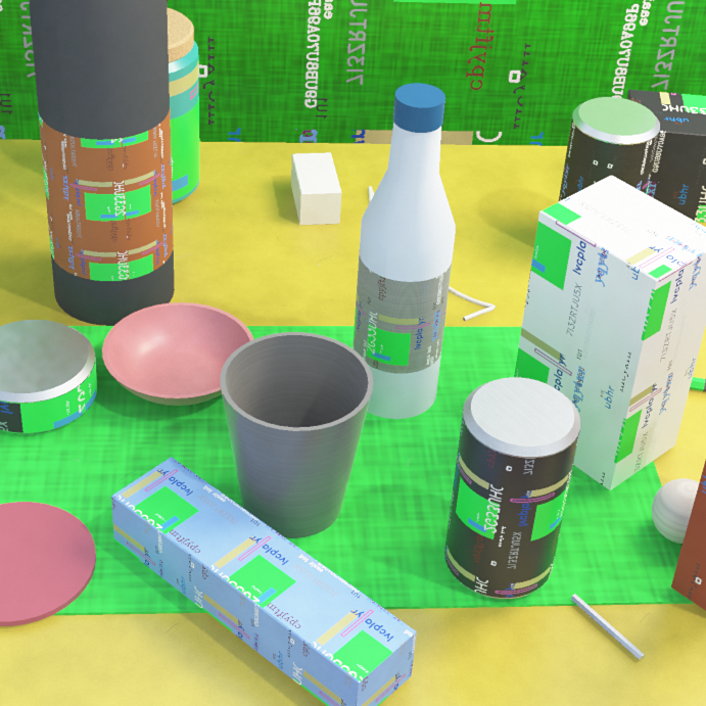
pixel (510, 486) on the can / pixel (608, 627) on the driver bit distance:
114 mm.
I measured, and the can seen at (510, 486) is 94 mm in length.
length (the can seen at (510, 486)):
94 mm.
